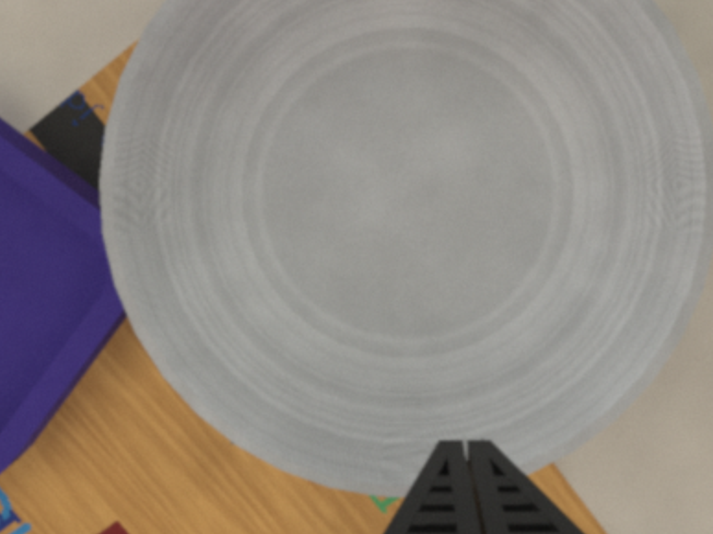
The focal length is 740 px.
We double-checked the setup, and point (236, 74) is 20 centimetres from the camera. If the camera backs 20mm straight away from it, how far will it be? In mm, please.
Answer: Going by the figure you gave, it's 220mm.
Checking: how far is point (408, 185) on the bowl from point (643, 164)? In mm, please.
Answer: Straight line: 64mm.
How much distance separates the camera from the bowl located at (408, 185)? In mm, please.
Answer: The depth is 212mm.
